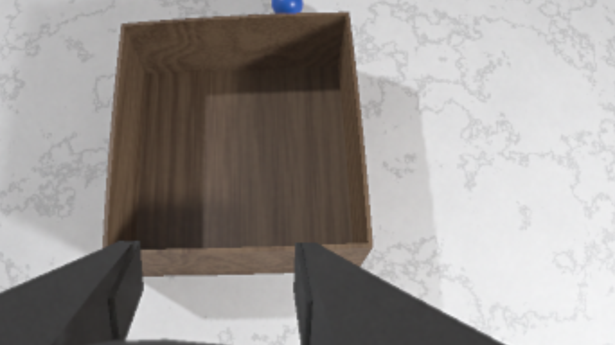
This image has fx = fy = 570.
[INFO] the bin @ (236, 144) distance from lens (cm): 44.3
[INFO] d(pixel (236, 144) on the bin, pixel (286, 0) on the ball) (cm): 13.1
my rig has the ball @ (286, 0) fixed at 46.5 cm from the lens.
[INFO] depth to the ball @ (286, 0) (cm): 46.5
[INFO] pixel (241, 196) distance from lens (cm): 42.8
